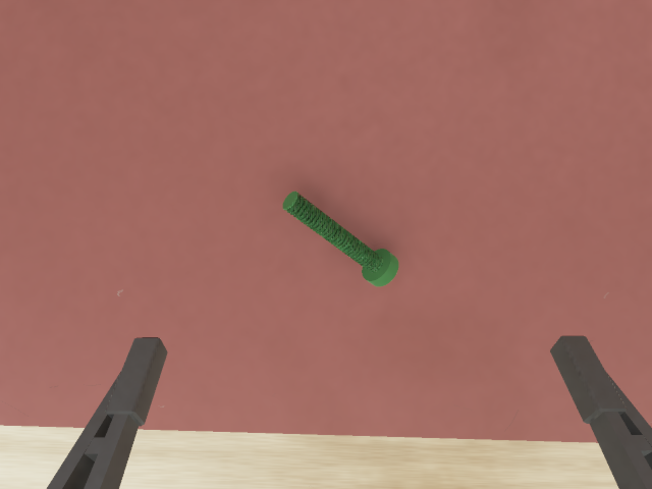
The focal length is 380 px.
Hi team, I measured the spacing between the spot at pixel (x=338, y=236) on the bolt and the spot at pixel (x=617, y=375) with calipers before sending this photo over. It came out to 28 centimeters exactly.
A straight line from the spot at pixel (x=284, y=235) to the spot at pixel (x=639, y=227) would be 17.3 centimeters long.
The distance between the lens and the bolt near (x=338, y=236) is 17.3 centimeters.
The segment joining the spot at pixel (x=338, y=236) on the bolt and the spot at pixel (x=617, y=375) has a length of 28 centimeters.
